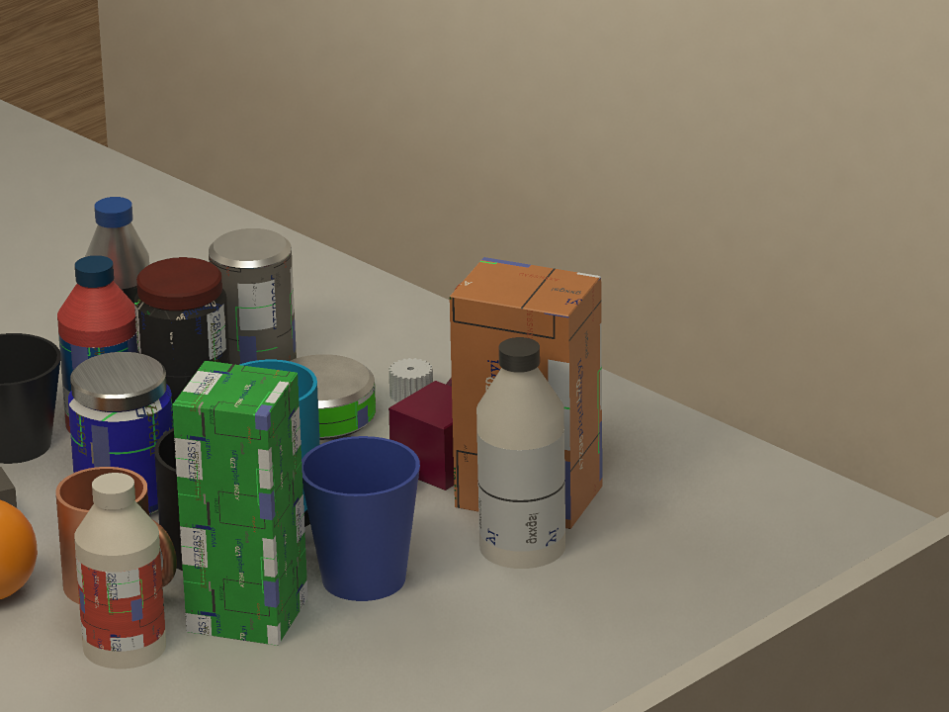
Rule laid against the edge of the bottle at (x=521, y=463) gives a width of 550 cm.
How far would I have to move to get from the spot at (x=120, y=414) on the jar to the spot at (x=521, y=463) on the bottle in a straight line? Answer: Roughly 31 cm in a straight line.
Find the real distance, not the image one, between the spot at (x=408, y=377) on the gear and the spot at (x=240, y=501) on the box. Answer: It comes to 38 cm.
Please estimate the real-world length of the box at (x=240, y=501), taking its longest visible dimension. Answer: Roughly 20 cm.
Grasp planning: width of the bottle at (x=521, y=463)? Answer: 550 cm can't be right. It looks like about 6 cm.
